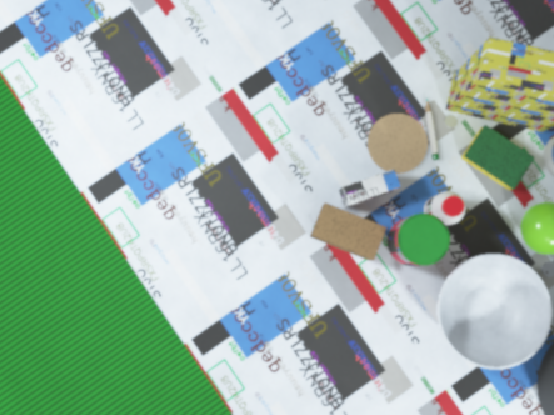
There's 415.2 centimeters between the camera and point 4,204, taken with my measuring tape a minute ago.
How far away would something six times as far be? Going by the figure you gave, it's 2491.2 centimeters.
